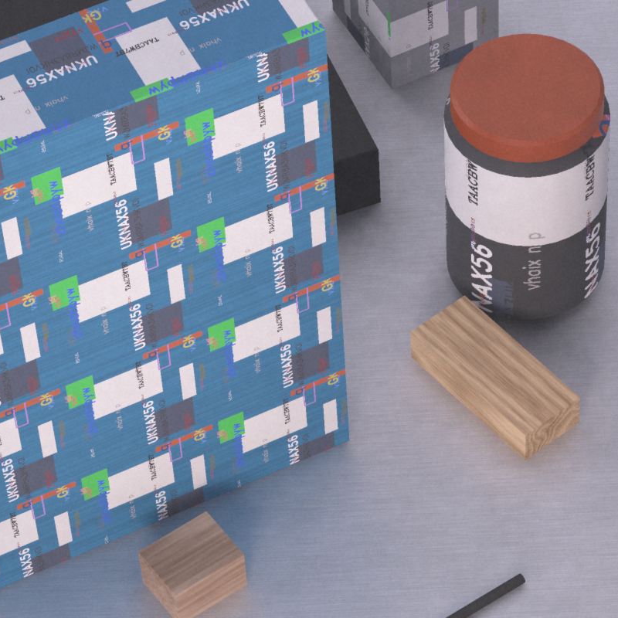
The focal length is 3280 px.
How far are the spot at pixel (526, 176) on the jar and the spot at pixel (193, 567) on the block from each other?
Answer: I'd say 0.24m.
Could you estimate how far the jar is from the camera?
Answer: The depth is 1.53m.
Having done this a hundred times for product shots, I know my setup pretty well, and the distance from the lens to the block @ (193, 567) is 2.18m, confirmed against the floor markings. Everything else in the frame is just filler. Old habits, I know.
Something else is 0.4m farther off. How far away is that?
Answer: Going by the figure you gave, it's 2.58m.
